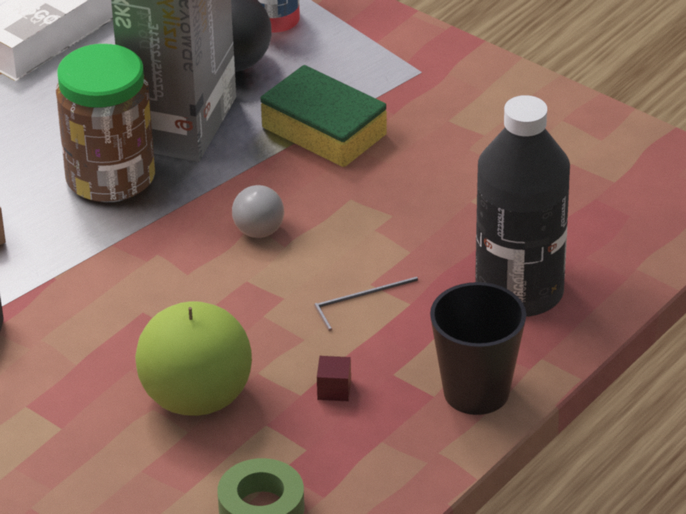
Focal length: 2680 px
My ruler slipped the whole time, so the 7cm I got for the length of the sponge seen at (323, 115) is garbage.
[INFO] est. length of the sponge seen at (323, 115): 9cm
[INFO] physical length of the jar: 12cm
